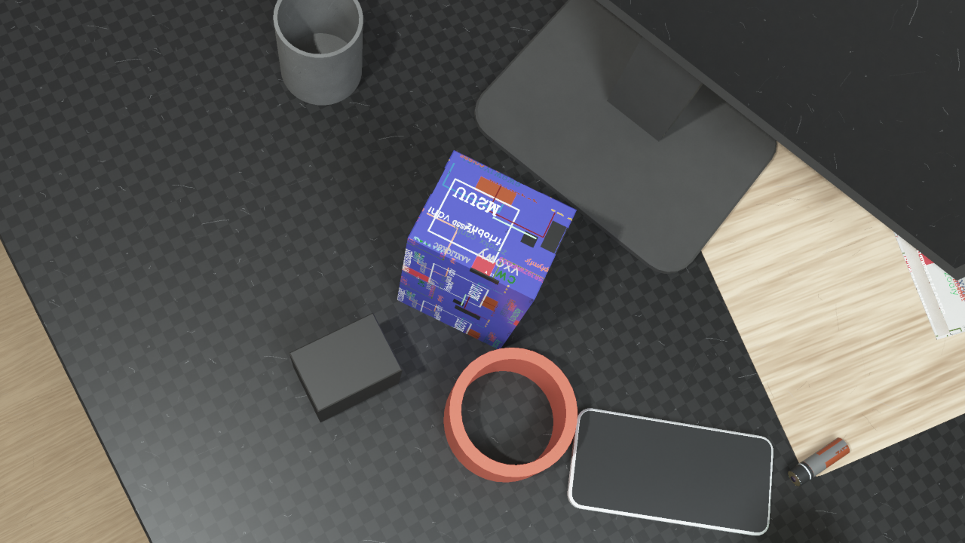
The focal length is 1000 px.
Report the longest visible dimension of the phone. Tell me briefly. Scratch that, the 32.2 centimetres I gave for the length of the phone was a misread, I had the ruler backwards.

close to 15.6 centimetres

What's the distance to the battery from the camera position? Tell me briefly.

Roughly 76.6 centimetres.

